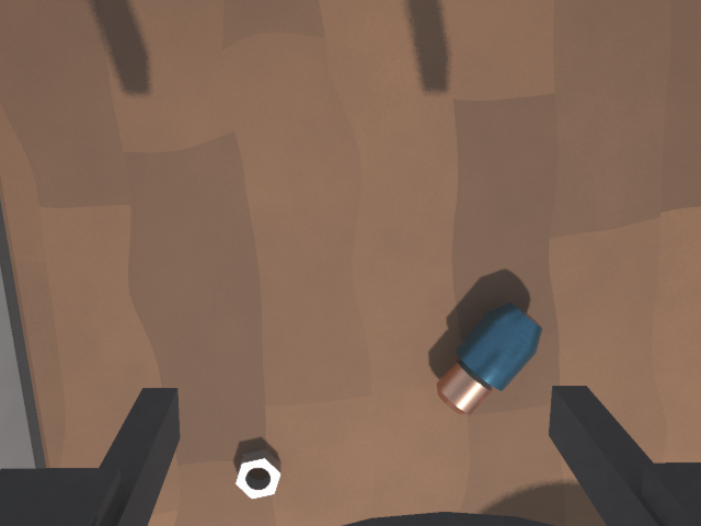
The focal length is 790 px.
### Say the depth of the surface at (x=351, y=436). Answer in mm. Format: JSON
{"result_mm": 259}

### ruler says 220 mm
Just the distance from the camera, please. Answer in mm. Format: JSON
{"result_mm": 220}

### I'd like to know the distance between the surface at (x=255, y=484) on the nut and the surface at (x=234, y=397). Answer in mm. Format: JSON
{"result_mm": 26}

